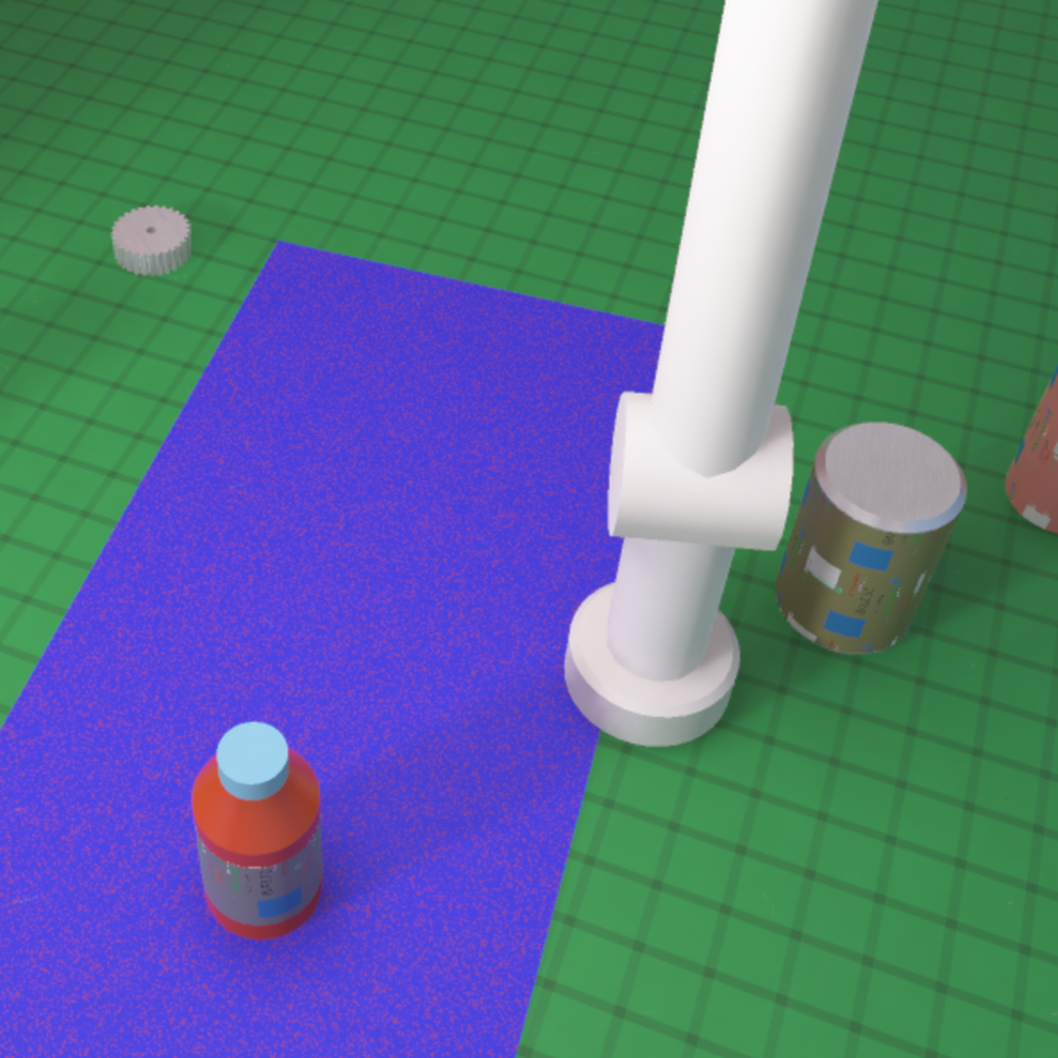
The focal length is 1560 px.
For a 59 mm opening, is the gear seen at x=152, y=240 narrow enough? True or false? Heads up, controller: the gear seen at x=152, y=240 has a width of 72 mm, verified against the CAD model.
false
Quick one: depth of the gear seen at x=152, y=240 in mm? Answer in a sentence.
The camera is 1434 mm from the gear seen at x=152, y=240.
